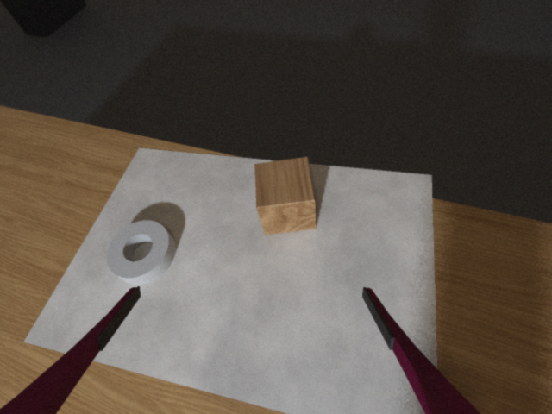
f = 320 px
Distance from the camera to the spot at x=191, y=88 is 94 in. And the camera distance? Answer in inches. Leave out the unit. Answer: 94
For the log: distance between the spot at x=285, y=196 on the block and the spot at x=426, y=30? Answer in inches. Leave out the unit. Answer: 104.6
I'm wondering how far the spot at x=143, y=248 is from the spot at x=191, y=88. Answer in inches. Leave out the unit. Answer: 86.1
